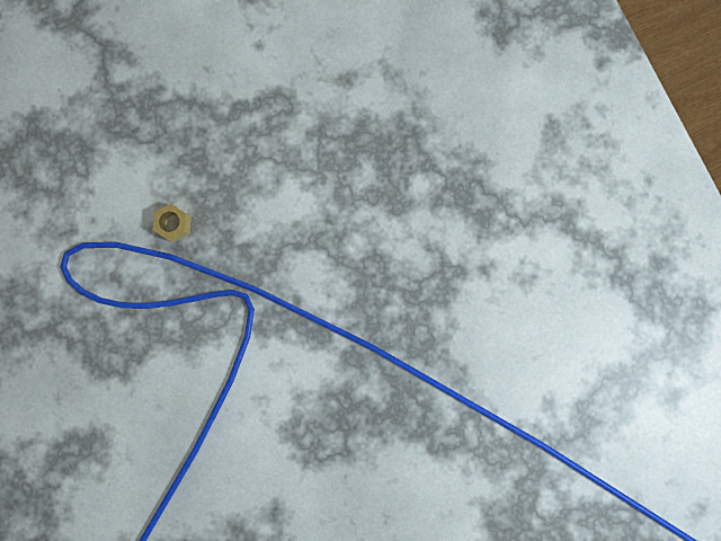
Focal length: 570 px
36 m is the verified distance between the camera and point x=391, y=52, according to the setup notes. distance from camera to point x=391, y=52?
About 36.2 cm, going by the photo. Is 36 m a typo?

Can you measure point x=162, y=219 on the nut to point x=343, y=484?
19.2 cm

